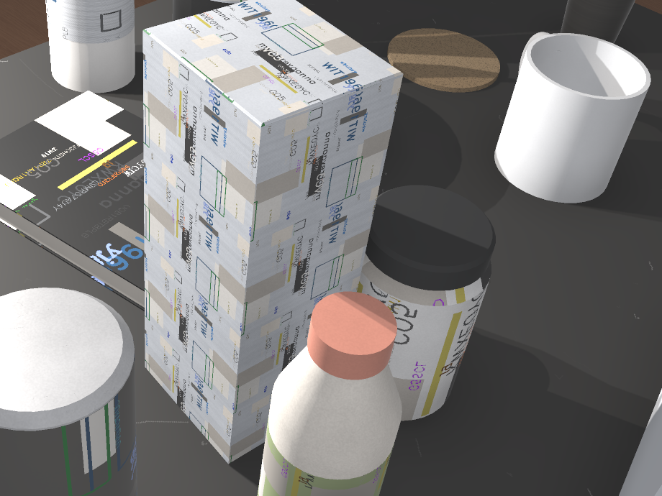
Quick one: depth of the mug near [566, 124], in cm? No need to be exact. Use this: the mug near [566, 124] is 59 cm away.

59 cm.

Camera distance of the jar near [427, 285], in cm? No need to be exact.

Around 41 cm.

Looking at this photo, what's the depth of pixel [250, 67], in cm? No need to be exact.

Around 33 cm.

